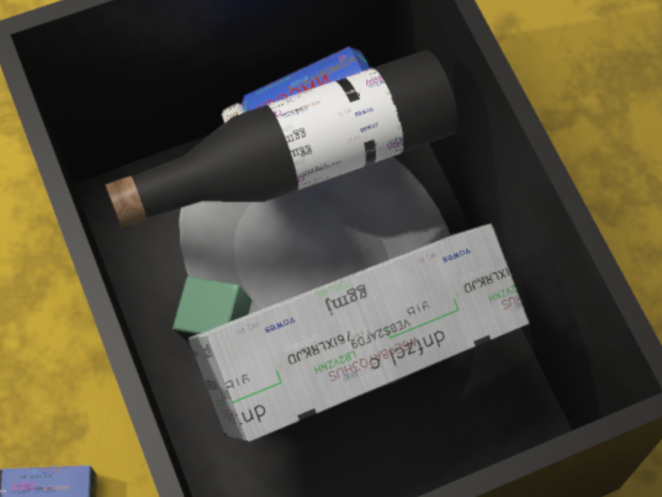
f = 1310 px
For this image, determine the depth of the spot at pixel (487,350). 99 cm
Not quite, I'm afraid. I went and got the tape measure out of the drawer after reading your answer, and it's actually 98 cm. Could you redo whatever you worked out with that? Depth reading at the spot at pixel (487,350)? 98 cm
